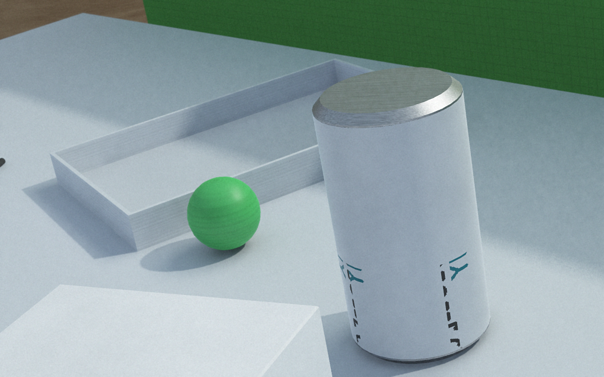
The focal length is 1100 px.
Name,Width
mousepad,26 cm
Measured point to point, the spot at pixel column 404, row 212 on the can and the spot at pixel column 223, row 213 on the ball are 17.8 cm apart.
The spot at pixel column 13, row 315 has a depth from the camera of 61.4 cm.
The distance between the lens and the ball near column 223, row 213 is 61.9 cm.
